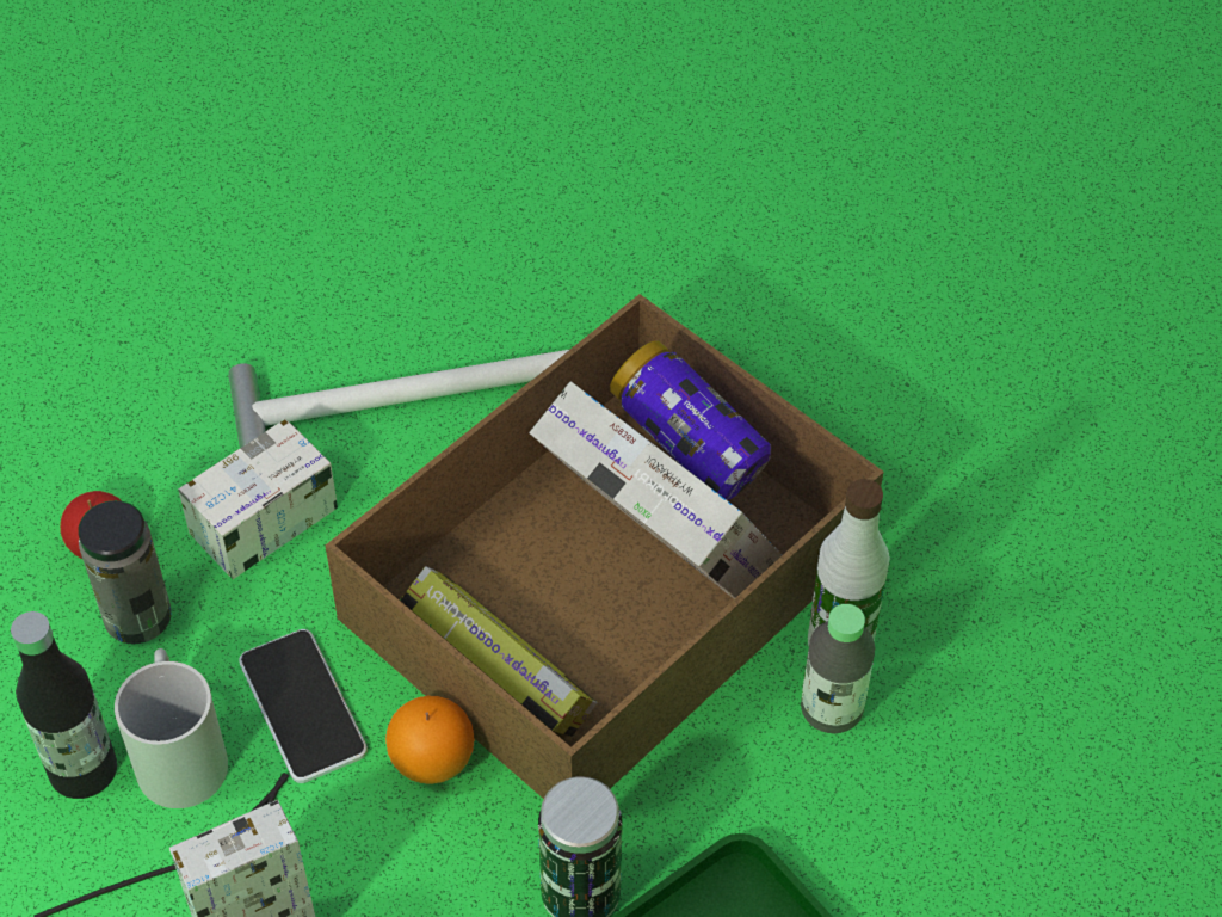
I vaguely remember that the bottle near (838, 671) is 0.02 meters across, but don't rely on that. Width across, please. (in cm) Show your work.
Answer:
Depth ~ 194.3 cm
Edge pixels: (807, 663), (871, 674)
Span in pixels = sqrt((871 - 807)**2 + (674 - 663)**2) = 65 px
Focal length ~ 2270 px
Actual span = depth * span in pixels / focal length = 194.3 * 65 / 2270 = 5.6 cm
